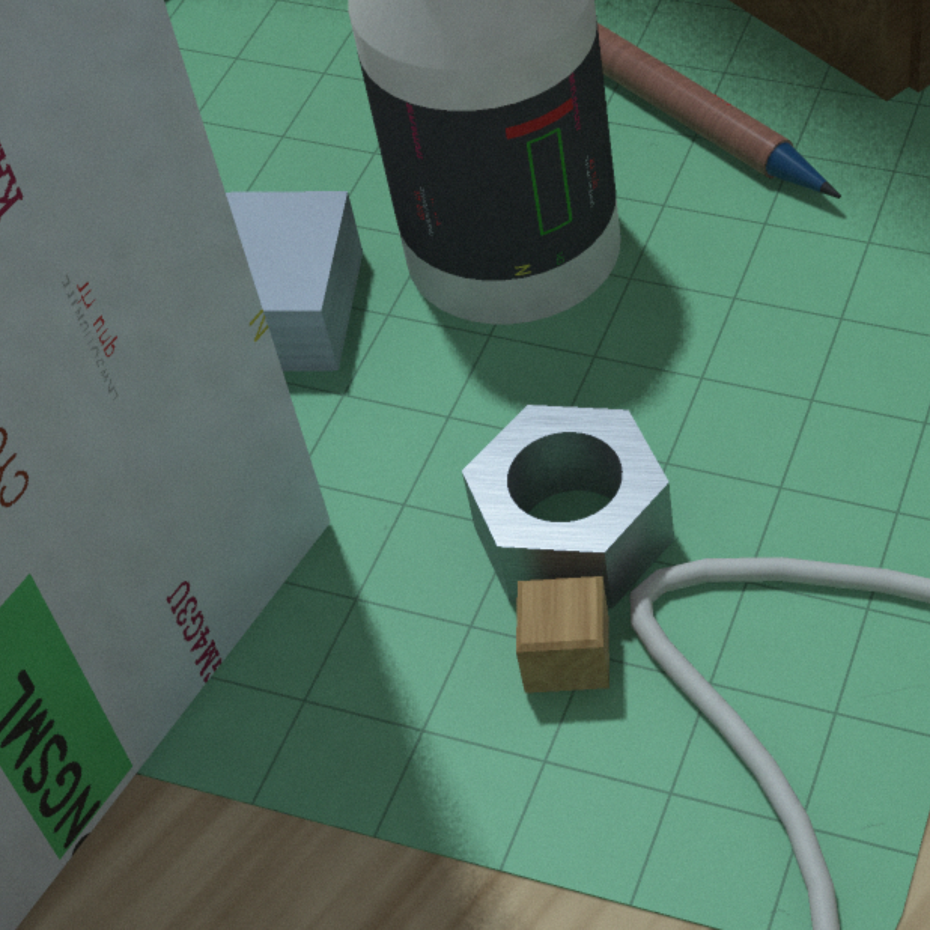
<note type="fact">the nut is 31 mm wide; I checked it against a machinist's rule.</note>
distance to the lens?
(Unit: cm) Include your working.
Physical size = 3.1 cm, as given
Edges: (468, 501), (671, 511)
Size in pixels = √((671 − 468)² + (511 − 501)²) = 203 px
Focal length ≈ 1950 px
Distance = focal length × physical size ÷ size in pixels = 1950 × 3.1 ÷ 203 = 29.8 cm
